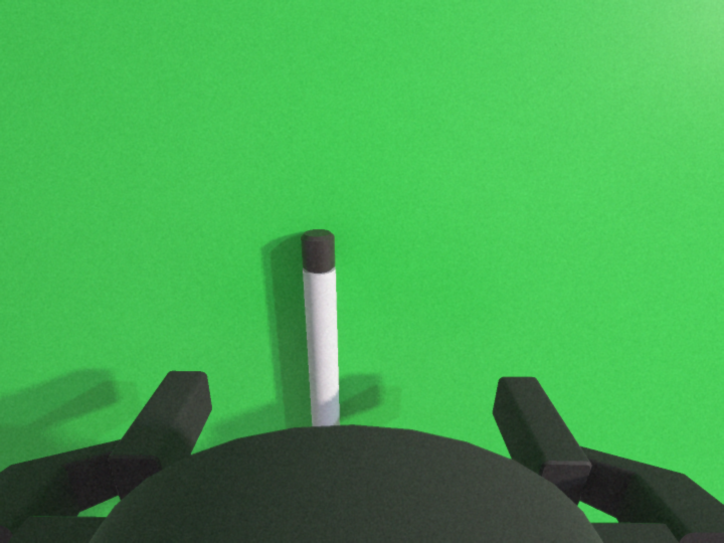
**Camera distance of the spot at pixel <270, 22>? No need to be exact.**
0.1 m

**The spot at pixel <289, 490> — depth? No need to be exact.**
0.04 m

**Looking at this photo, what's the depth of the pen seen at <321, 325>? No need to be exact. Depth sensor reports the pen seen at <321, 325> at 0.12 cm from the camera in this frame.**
It looks closer to 0.12 m, so I'd double-check that 0.12 cm.

